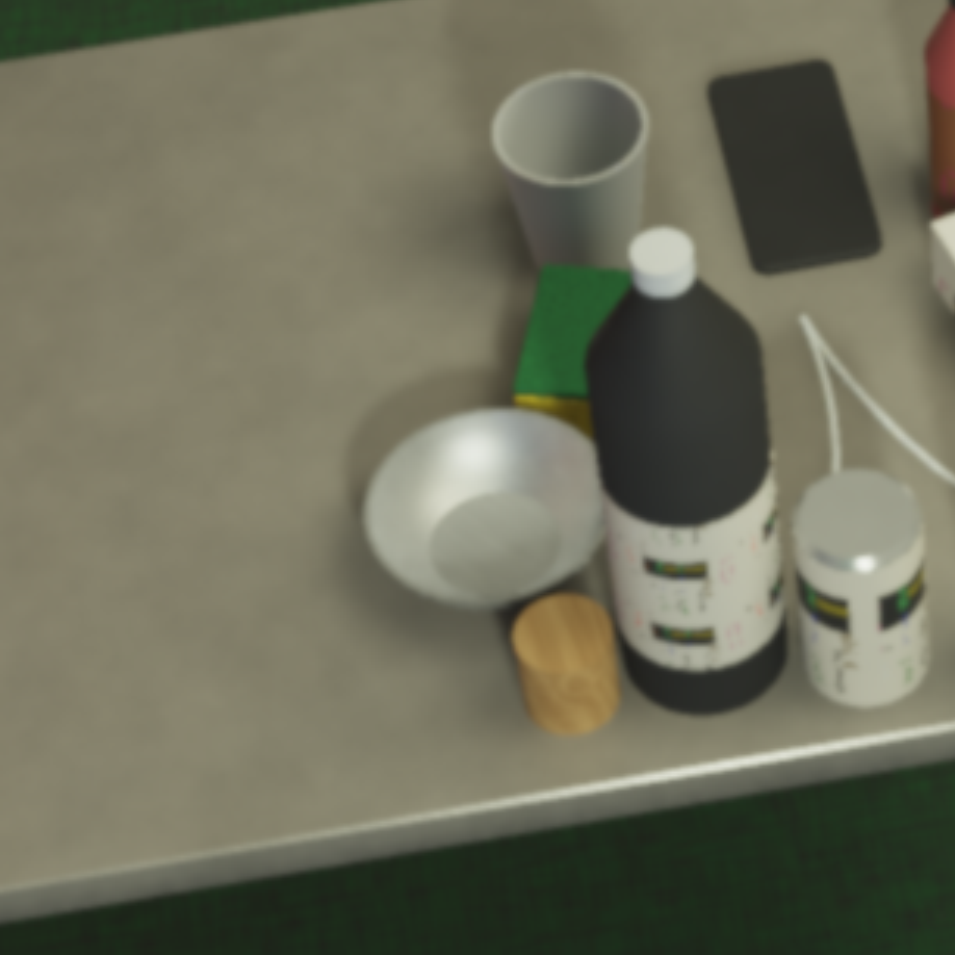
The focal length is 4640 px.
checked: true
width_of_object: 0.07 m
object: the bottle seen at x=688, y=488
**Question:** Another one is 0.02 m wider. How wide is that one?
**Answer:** 0.09 m

